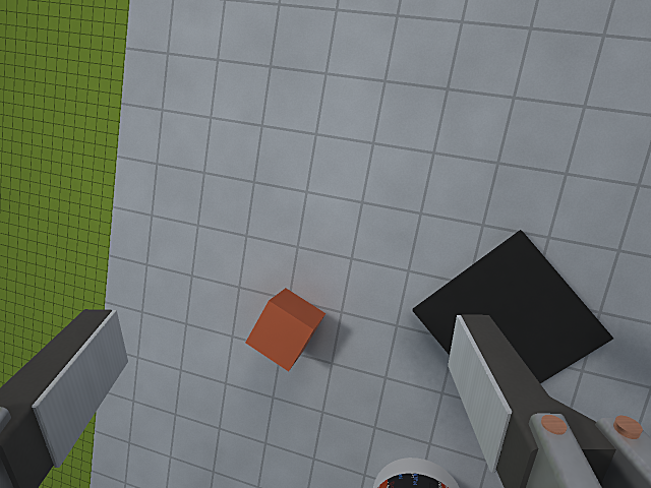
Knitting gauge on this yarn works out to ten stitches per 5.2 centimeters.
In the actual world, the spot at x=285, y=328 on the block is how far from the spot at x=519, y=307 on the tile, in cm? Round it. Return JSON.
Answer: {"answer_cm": 13}
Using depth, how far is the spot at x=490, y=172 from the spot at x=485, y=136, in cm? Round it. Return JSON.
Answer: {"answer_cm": 2}
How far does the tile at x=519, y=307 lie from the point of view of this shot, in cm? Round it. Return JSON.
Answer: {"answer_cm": 23}
